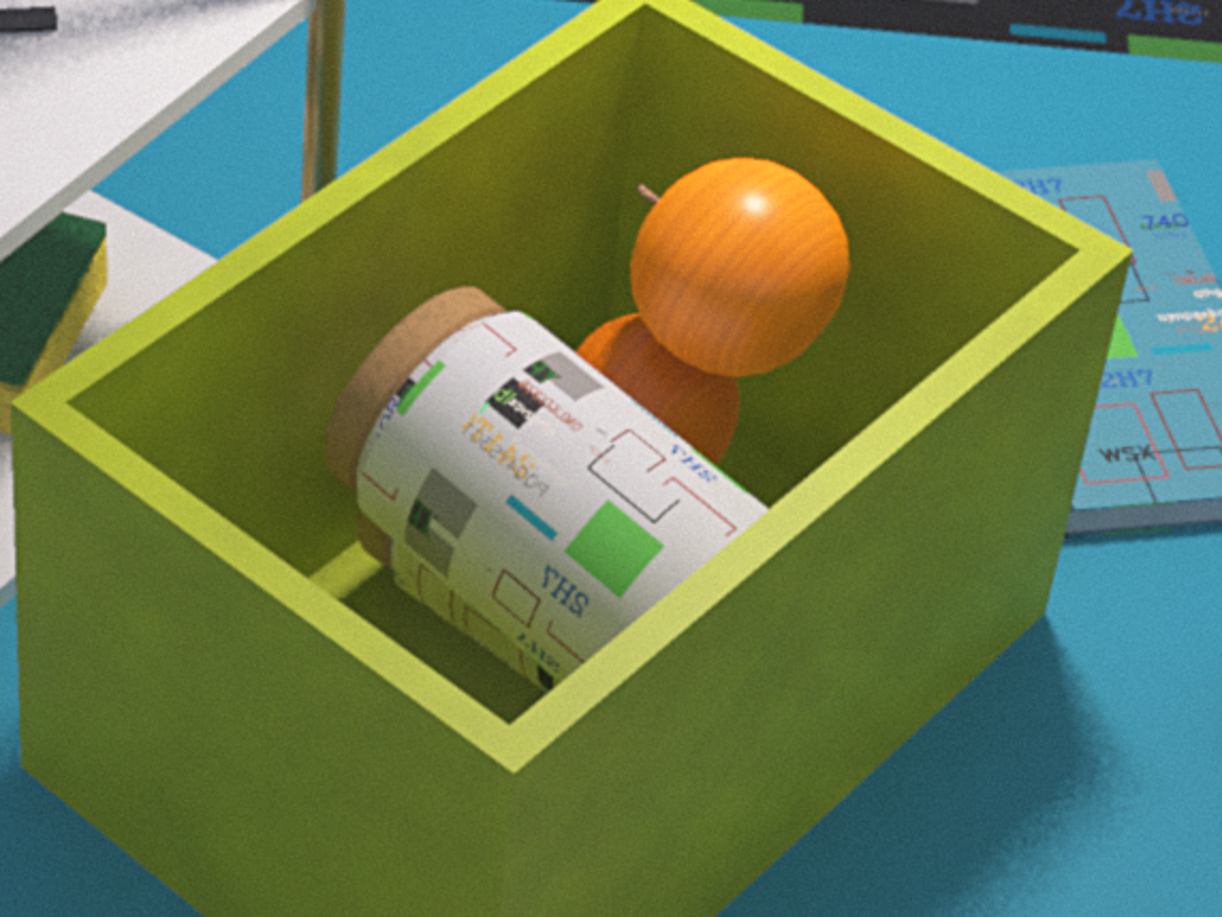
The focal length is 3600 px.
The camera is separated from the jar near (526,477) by 1.1 m.
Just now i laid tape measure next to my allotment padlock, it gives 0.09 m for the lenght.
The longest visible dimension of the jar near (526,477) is 0.12 m.
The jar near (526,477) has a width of 0.08 m.
